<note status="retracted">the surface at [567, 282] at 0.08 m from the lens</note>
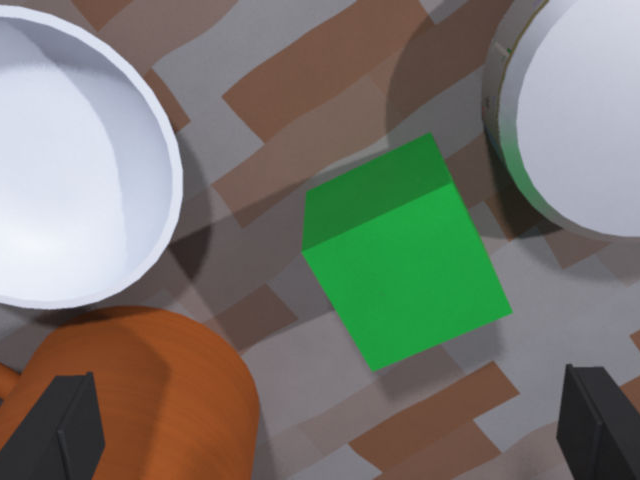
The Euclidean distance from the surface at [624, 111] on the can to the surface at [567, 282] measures 0.08 m.
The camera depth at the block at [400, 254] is 0.21 m.
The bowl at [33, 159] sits 0.24 m from the camera.
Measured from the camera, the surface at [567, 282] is 0.26 m away.
